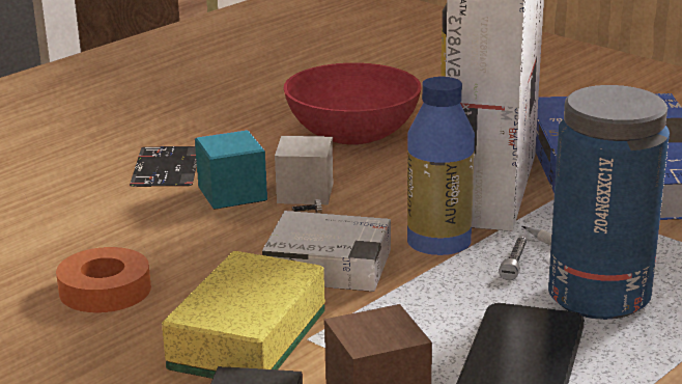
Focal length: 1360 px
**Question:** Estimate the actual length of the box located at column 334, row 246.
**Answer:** 93 mm

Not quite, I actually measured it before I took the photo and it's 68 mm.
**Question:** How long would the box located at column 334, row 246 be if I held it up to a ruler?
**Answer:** 68 mm

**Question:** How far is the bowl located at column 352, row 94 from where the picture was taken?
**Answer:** 962 mm

